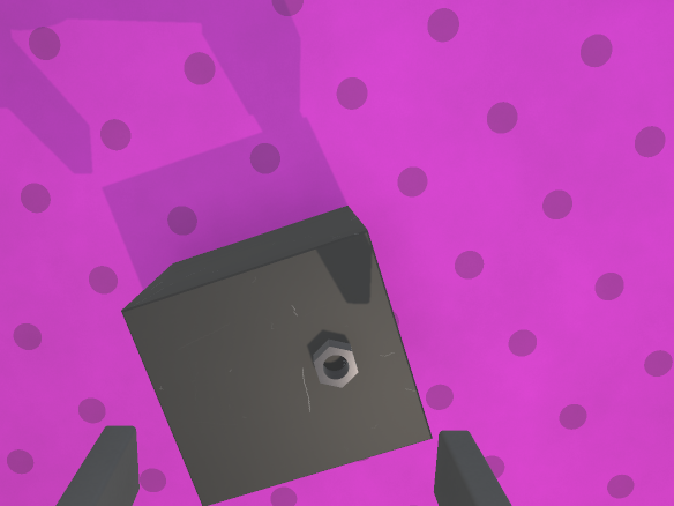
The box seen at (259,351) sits 9 inches from the camera.
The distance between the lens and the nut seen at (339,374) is 9 inches.
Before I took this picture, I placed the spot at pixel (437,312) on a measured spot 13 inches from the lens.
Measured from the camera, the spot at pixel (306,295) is 9 inches away.
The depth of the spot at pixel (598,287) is 13 inches.
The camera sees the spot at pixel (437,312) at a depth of 13 inches.
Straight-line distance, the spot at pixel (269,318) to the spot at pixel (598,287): 8 inches.
